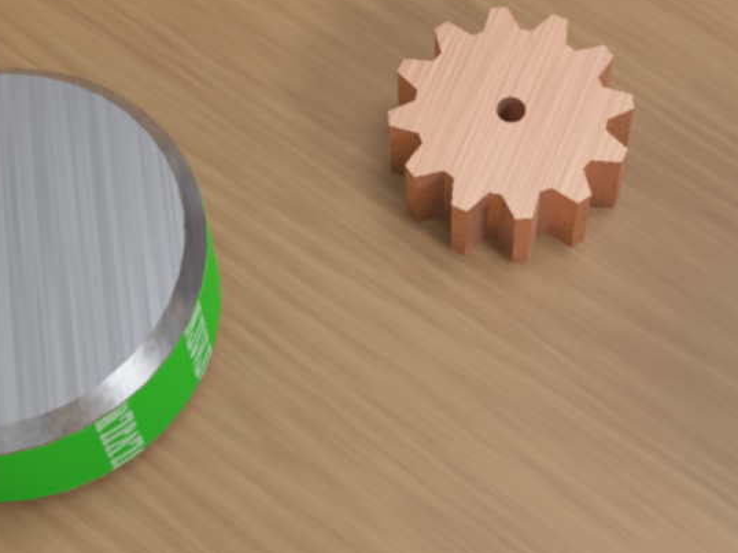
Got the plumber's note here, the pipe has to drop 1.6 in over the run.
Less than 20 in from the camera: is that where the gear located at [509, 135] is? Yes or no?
yes
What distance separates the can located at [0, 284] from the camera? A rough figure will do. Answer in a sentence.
The can located at [0, 284] is at a depth of 14 in.
